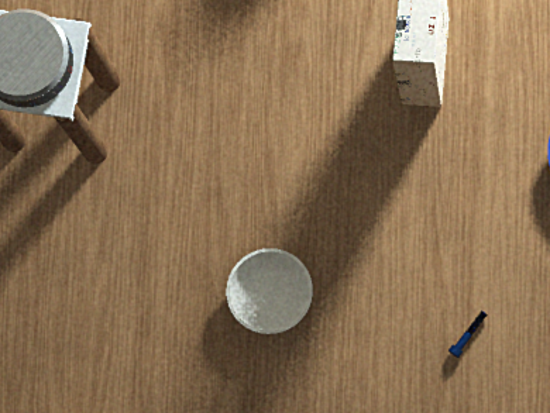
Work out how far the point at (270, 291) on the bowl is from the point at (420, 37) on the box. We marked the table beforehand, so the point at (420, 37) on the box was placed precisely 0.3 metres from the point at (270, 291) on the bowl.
Using the given value, 0.3 metres.
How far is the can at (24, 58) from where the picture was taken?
Depth: 2.45 metres.
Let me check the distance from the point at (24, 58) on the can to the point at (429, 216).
It comes to 0.43 metres.
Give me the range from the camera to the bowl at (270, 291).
Depth: 2.62 metres.
